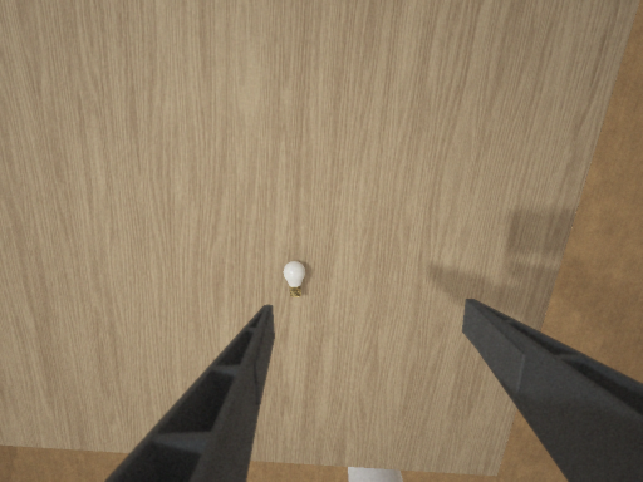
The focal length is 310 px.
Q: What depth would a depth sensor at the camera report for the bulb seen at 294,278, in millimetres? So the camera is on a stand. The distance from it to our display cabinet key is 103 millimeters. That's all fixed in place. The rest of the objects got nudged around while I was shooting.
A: 346 millimeters
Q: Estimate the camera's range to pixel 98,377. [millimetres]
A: 412 millimeters
